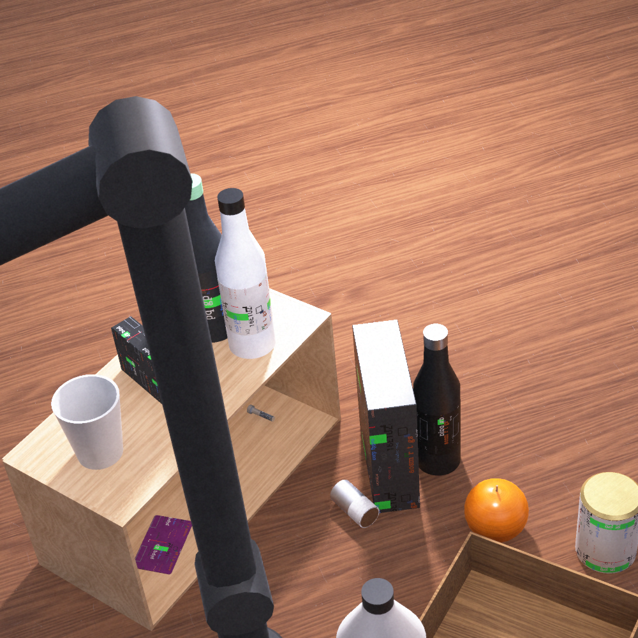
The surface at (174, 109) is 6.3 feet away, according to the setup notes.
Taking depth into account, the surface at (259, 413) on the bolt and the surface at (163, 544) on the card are 0.6 feet apart.
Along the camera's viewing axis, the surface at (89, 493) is 3.8 feet out.
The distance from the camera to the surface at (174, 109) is 6.3 feet.
